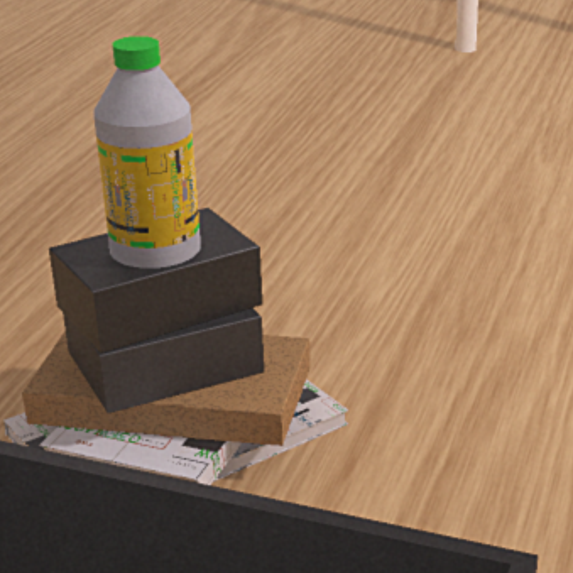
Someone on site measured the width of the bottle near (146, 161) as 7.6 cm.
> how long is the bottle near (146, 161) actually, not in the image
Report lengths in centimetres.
The longest visible dimension of the bottle near (146, 161) is 18.6 cm.
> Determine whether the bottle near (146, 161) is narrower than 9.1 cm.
yes
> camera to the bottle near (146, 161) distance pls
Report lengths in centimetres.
The range from the camera to the bottle near (146, 161) is 103.4 cm.
